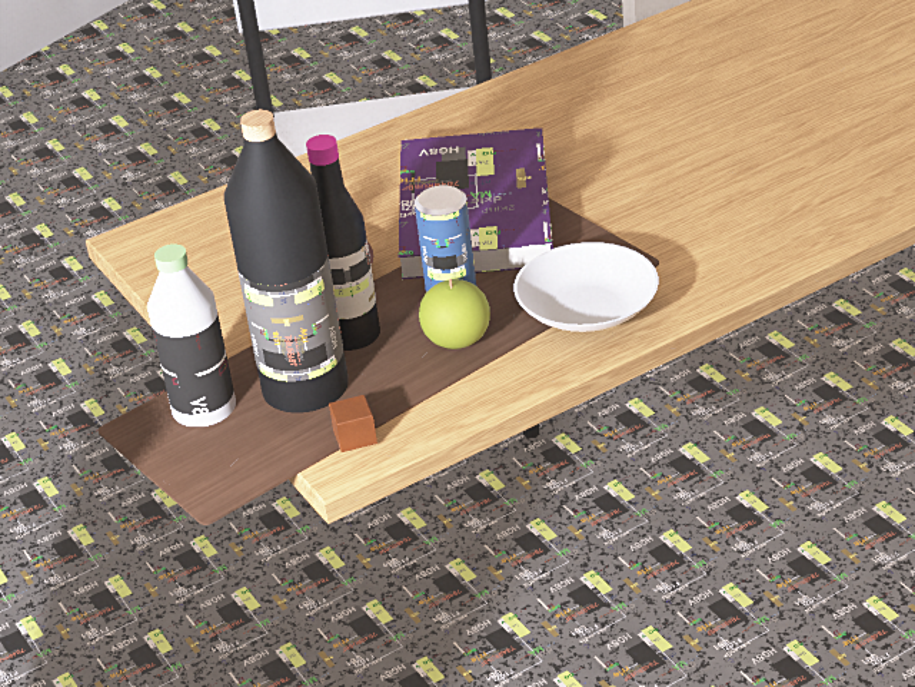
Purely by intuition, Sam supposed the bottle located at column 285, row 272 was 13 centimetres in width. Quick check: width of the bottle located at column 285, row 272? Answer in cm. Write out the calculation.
Distance ≈ 188.7 cm
Endpoints: (238, 269), (326, 253)
Size in the image = √((326 − 238)² + (269 − 253)²) = 89 px
Focal length ≈ 1990 px
Real size = distance × size in the image / focal length = 188.7 × 89 / 1990 = 8.4 cm
